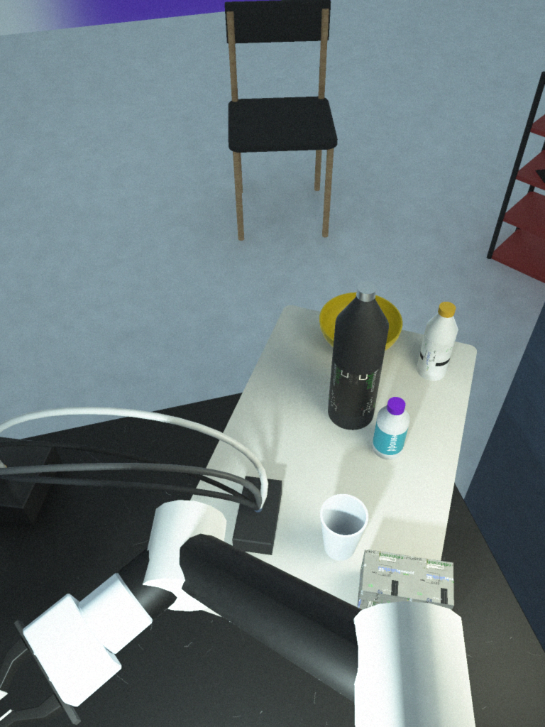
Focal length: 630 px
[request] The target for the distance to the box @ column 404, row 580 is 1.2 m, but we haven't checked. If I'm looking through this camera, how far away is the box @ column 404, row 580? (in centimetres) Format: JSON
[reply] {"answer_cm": 91.1}
